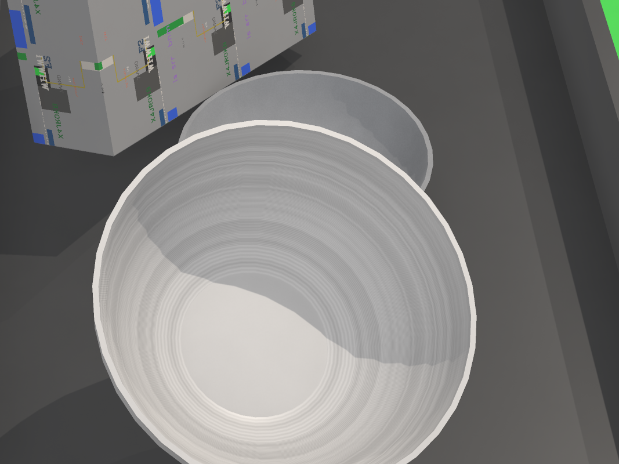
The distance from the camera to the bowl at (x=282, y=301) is 97.8 centimeters.
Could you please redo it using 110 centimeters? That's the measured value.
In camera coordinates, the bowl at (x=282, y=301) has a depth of 110 centimeters.
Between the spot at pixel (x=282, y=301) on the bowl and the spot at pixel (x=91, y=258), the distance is 16.8 centimeters.
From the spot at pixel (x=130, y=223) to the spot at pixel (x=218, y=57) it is 24.9 centimeters.
